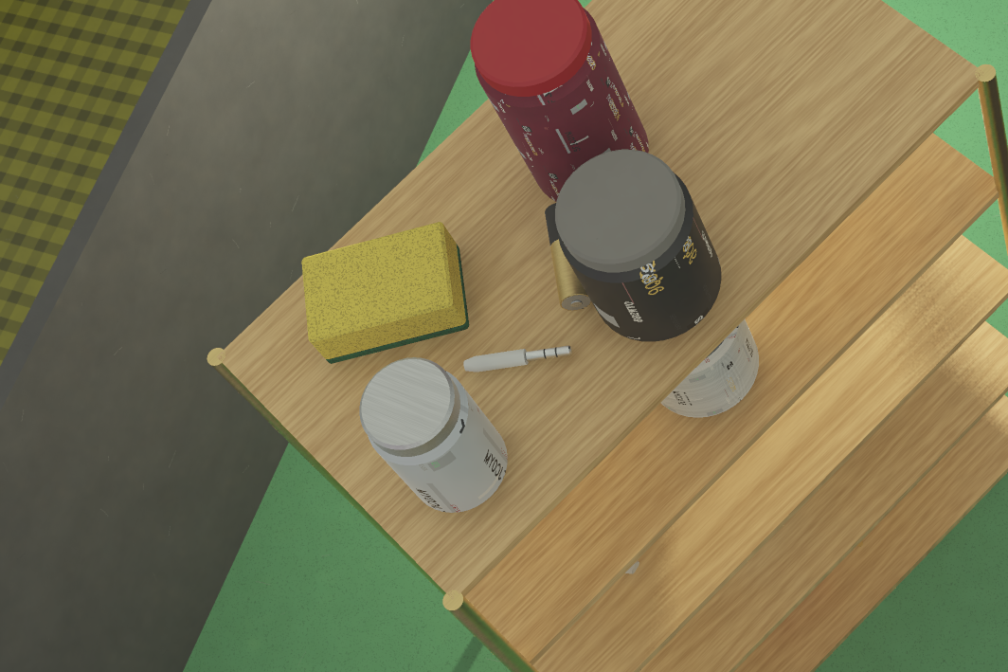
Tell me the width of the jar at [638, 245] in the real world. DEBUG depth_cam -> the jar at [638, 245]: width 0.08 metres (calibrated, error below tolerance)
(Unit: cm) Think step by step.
Real span: about 8.0 cm (from the question)
Answer: 8.0 cm
